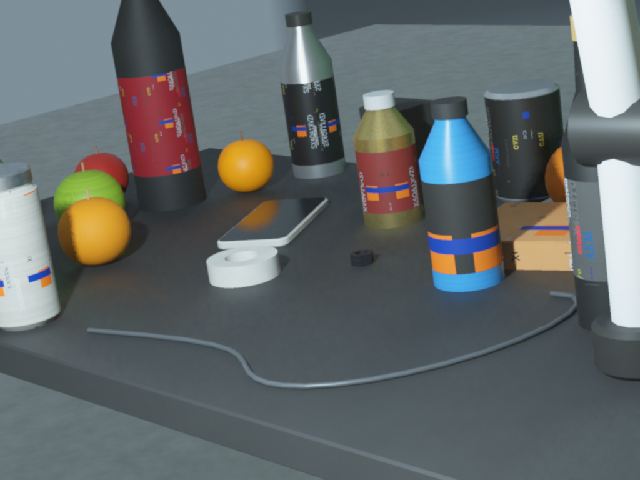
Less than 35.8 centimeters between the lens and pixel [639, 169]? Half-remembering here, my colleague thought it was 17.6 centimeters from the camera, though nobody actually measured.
No.

